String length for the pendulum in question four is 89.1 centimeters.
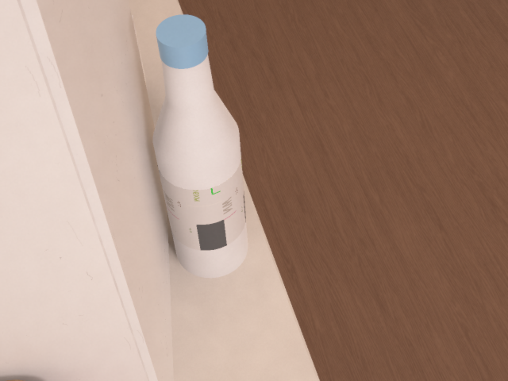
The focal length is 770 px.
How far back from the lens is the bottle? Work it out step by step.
Real size ≈ 5.8 cm
Edge pixels: (154, 150), (239, 141)
Size in the image = sqrt((239 - 154)^2 + (150 - 141)^2) = 85 px
Distance from the camera = focal length * real size / size in the image = 770 * 5.8 / 85 = 52.5 cm
